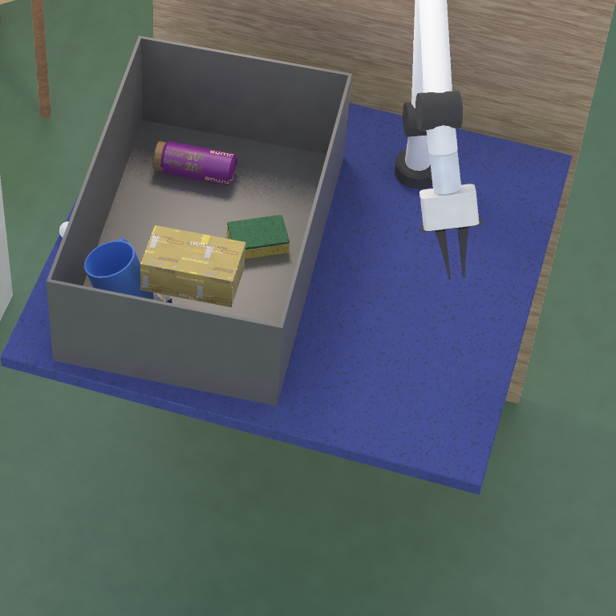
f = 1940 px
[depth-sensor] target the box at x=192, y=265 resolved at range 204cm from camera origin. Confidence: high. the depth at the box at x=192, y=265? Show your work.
Depth ≈ 204.0 cm (given)
Answer: 204.0 cm
